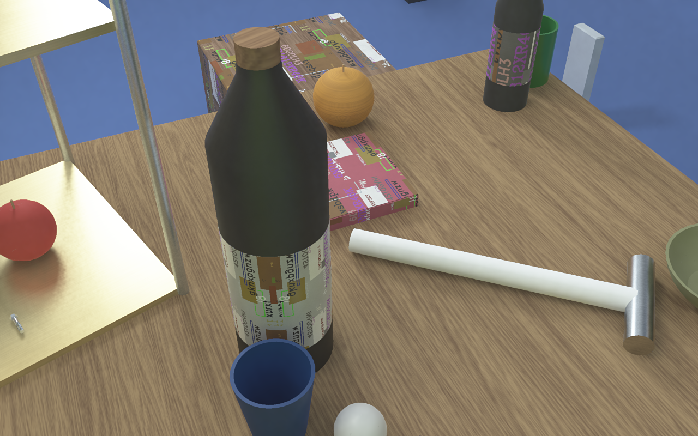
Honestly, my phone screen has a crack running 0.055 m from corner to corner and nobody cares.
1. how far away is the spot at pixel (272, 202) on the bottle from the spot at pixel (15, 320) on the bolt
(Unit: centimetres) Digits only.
33.3
